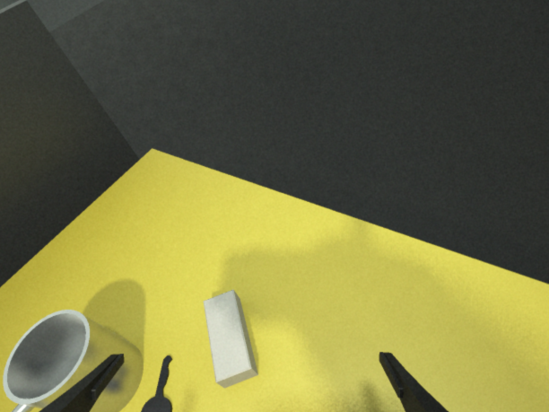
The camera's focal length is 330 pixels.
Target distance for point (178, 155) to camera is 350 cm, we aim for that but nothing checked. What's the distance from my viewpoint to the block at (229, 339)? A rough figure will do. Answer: Roughly 28 cm
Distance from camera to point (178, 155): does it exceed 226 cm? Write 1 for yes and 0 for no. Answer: 0
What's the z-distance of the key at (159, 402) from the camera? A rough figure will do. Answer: Roughly 28 cm
